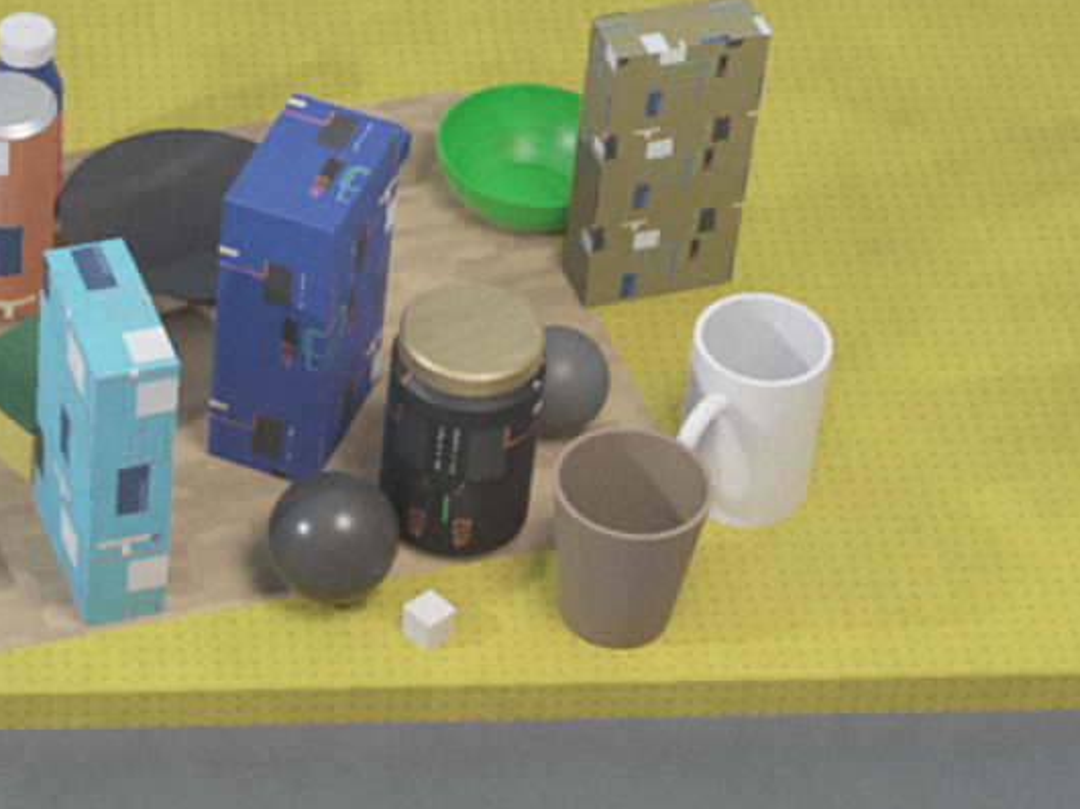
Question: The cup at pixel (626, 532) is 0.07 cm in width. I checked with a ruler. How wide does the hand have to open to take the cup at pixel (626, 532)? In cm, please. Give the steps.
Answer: 0.07 cm can't be right, so I'll go by the picture.
Depth ≈ 226.3 cm
Opposite edges: (557, 537), (697, 537)
Size in the image = 697 - 557 = 140 px
Focal length ≈ 4660 px
Actual size = depth · size in the image / focal length = 226.3 · 140 / 4660 = 6.8 cm
